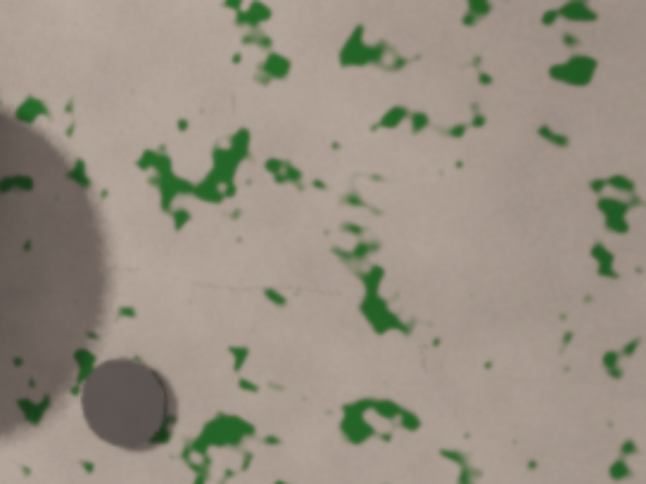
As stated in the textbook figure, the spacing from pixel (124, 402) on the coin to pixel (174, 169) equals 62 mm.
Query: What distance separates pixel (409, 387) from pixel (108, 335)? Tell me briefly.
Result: It comes to 79 mm.
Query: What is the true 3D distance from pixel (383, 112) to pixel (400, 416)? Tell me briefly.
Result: 73 mm
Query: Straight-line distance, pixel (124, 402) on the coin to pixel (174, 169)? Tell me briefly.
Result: 62 mm
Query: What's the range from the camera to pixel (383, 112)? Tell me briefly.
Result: It's 205 mm away.
